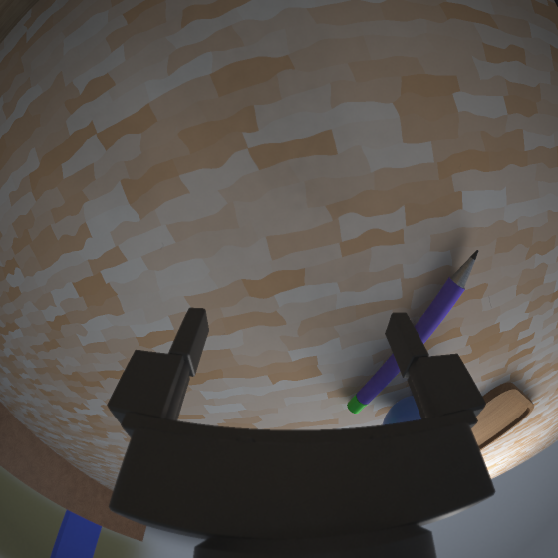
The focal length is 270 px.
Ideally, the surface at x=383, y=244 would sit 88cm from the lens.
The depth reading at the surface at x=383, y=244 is 13cm.
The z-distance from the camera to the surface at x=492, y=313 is 15cm.
